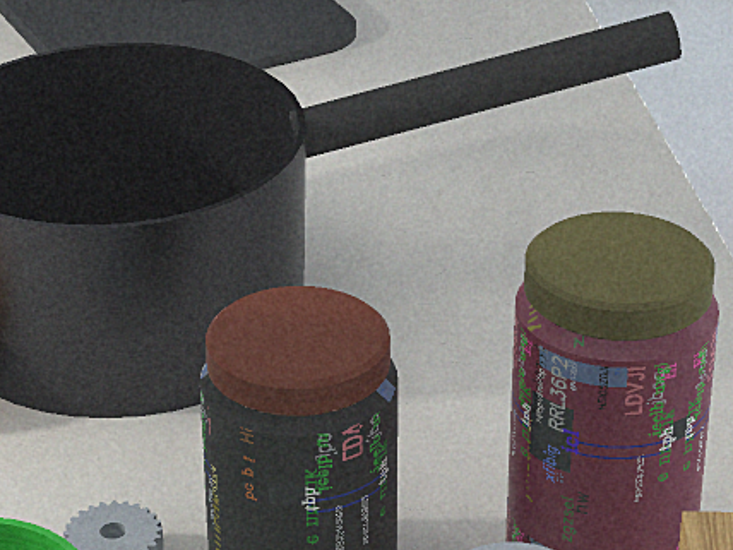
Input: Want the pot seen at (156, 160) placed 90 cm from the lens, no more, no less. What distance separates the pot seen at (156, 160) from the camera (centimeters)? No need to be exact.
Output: 107
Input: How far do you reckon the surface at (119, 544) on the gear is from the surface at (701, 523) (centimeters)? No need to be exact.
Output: 25
